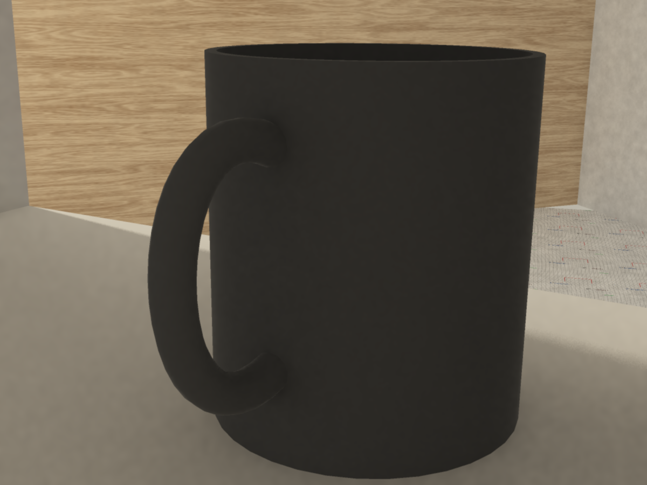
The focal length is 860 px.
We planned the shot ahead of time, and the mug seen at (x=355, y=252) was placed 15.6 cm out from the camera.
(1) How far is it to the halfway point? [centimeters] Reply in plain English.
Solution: Going by the figure you gave, it's 7.8 cm.
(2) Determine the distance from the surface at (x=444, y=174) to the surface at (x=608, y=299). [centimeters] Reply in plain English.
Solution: It comes to 266.1 cm.
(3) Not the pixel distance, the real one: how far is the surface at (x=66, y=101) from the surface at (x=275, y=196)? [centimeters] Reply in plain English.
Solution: I get 304.5 cm.
